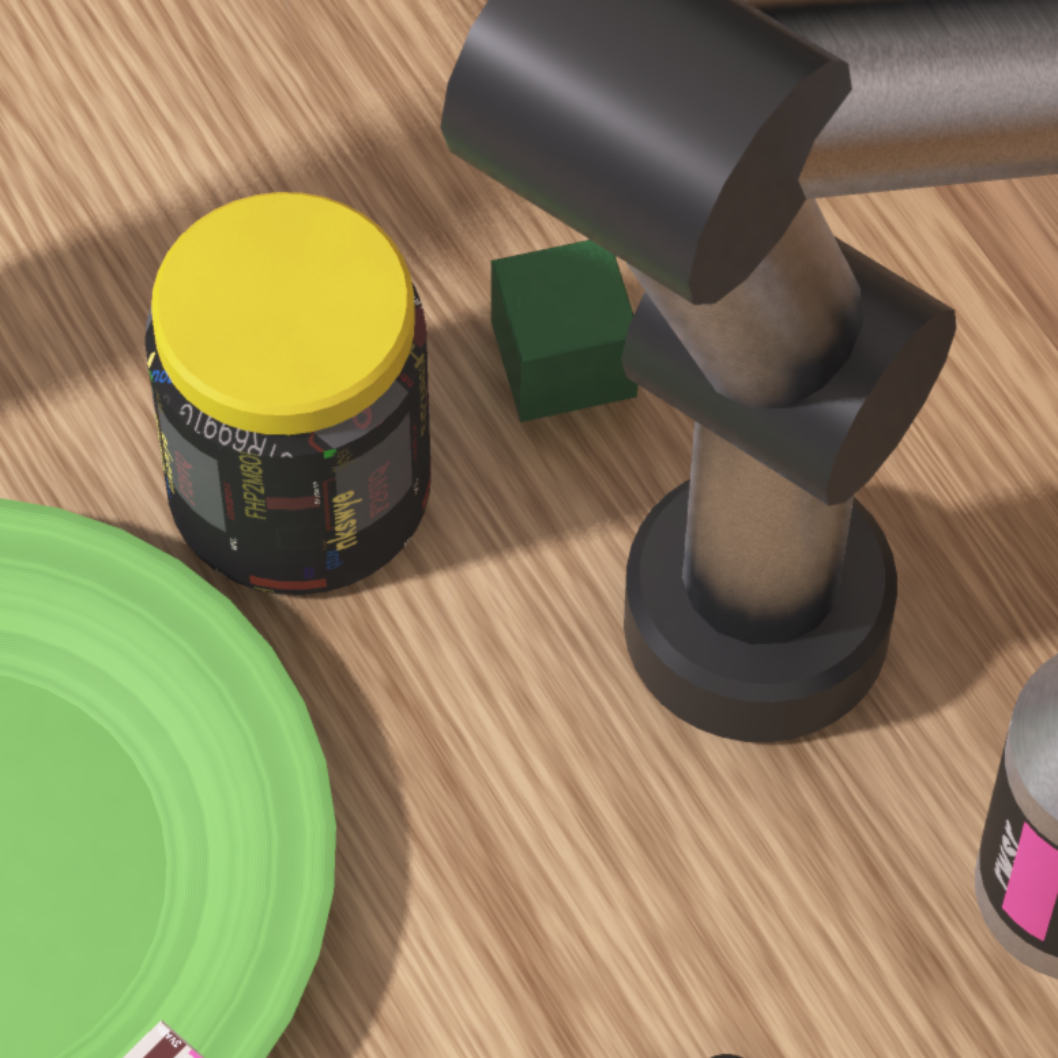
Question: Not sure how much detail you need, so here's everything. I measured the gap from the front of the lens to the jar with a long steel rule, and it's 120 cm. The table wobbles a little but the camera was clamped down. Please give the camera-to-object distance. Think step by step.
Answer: Depth ≈ 120.0 cm, as given
So the depth is 120.0 cm.
